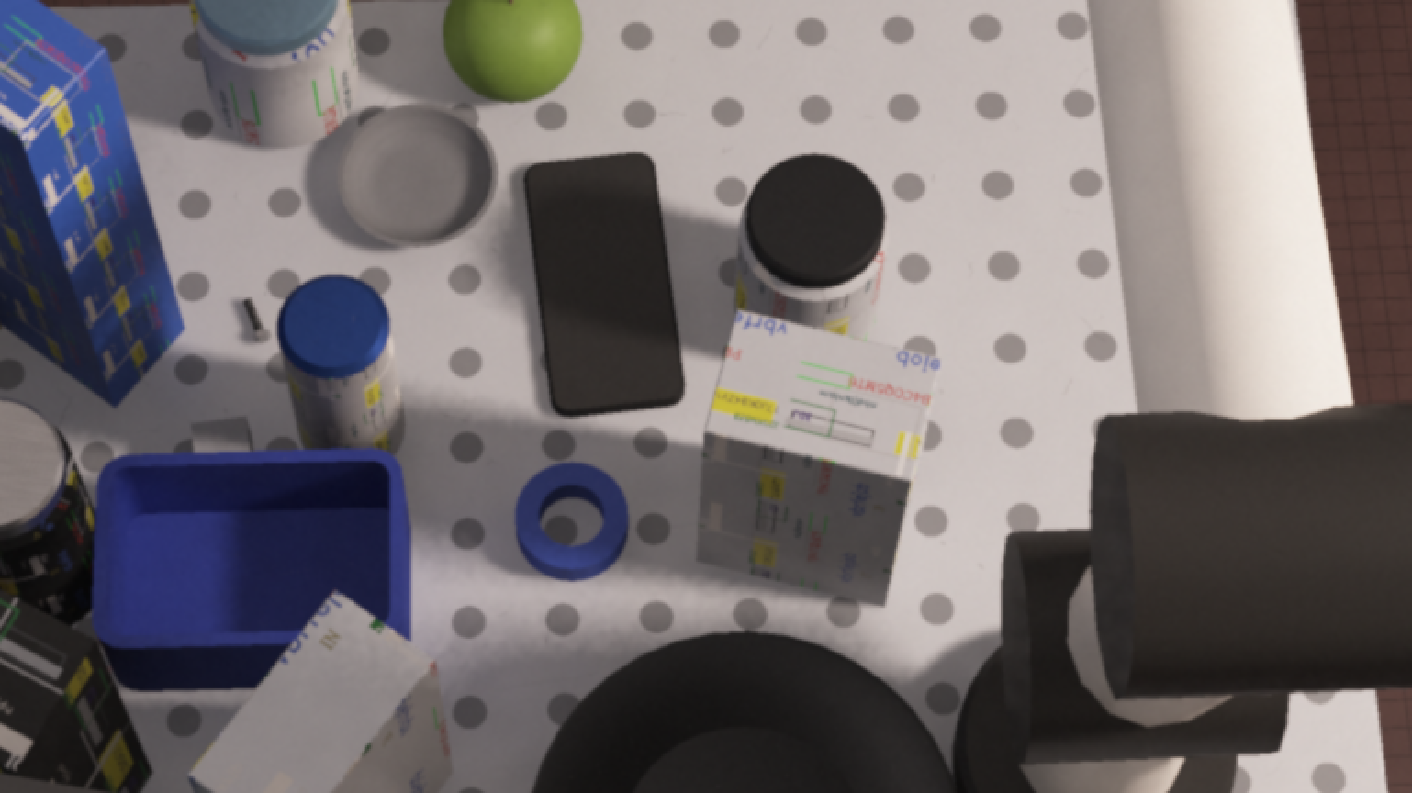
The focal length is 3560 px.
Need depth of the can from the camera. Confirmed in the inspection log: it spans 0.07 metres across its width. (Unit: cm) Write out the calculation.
Real span ≈ 7.0 cm (as stated)
Edge pixels: (285, 376), (395, 359)
Span in pixels = √((395 - 285)² + (376 - 359)²) = 111 px
Distance from the camera = focal length × real span / span in pixels = 3560 × 7.0 / 111 = 224.5 cm
